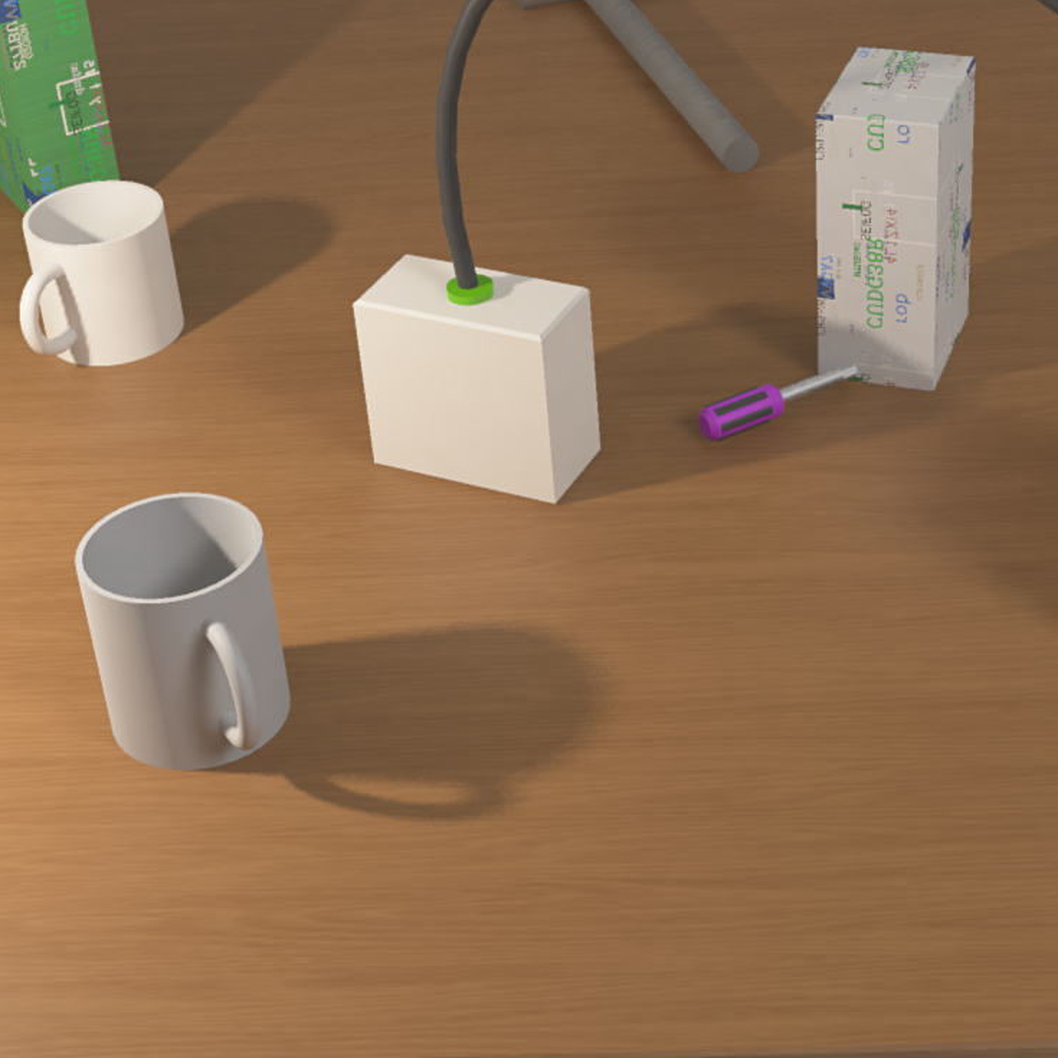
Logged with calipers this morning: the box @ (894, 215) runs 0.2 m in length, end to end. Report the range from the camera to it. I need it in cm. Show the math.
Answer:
Actual size = 20.0 cm, as given
Opposite edges: (887, 385), (897, 51)
Apparent size = √((897 - 887)² + (385 - 51)²) = 334 px
Focal length ≈ 2440 px
Distance from the camera = focal length × actual size / apparent size = 2440 × 20.0 / 334 = 146.1 cm
